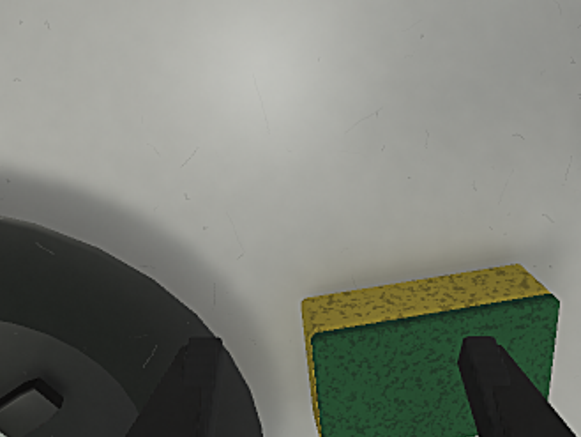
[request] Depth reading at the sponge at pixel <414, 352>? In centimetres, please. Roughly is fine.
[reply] around 23 cm
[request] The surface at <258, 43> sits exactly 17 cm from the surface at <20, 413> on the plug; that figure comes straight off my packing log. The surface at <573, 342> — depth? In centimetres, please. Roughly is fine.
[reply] around 27 cm
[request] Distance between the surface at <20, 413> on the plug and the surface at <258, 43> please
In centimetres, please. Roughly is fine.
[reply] 17 cm
